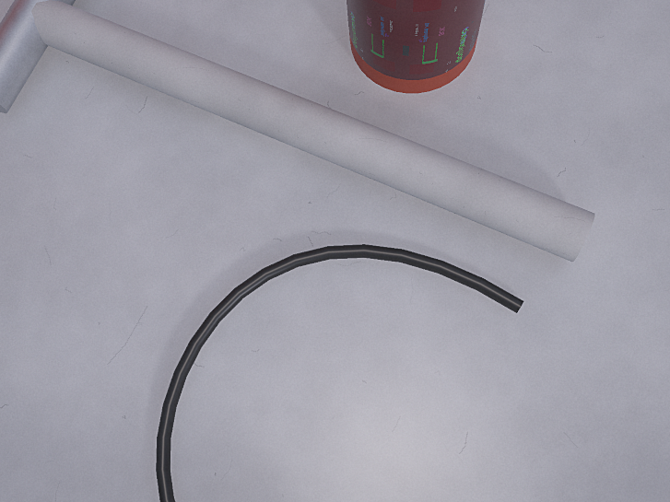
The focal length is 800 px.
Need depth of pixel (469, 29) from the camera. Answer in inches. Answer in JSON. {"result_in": 15.1}
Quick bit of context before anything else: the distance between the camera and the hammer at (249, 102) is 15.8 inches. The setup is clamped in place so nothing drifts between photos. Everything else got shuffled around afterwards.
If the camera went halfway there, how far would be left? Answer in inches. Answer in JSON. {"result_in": 7.9}
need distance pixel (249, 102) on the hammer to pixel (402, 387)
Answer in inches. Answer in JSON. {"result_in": 6.3}
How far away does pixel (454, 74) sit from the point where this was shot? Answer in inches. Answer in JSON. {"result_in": 16.5}
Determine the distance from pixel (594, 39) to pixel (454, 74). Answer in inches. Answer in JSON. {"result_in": 3}
